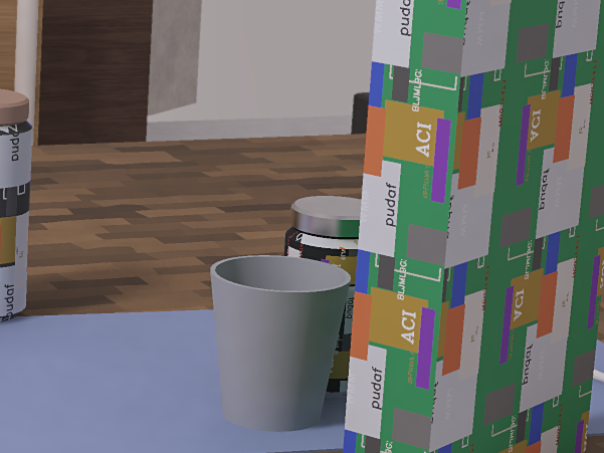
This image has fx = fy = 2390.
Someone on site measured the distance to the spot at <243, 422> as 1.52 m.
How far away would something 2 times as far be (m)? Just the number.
3.04
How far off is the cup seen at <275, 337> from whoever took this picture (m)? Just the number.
1.49
